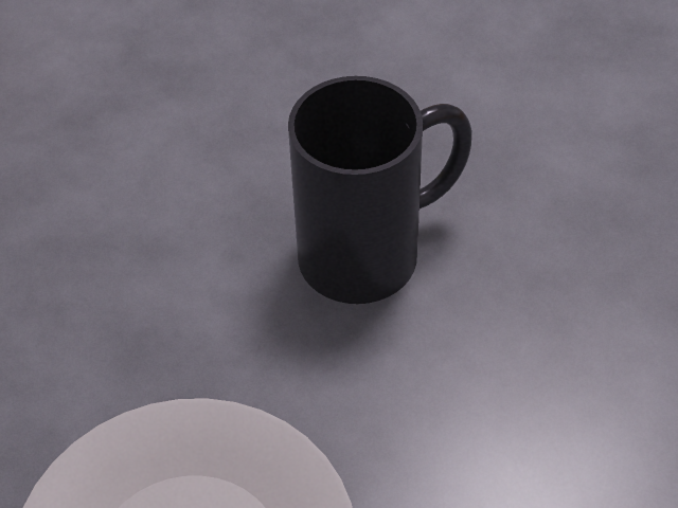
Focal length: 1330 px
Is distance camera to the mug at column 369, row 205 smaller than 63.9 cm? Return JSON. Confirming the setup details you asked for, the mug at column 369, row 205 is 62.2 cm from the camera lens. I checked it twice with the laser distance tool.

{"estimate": true}

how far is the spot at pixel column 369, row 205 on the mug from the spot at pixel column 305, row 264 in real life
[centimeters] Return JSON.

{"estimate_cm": 7.2}

